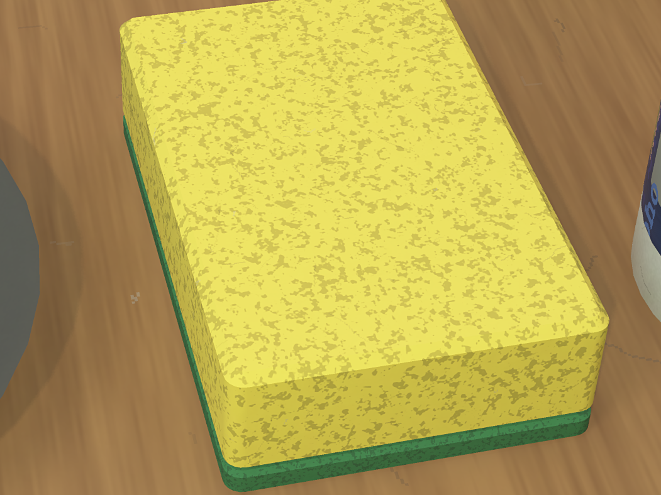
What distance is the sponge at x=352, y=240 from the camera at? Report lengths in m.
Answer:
0.367
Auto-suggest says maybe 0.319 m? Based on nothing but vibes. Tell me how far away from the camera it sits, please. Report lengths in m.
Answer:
0.367
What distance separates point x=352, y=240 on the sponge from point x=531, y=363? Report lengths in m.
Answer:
0.041
